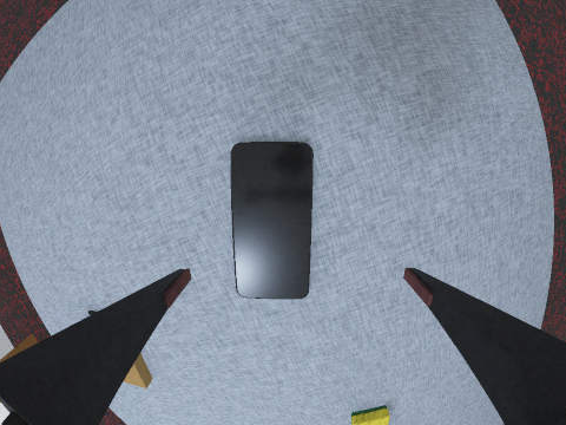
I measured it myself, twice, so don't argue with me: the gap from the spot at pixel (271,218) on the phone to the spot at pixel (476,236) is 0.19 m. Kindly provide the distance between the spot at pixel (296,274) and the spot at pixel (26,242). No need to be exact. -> 0.35 m
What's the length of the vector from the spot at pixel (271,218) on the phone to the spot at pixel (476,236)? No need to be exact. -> 0.19 m
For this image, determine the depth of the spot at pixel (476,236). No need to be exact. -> 0.18 m
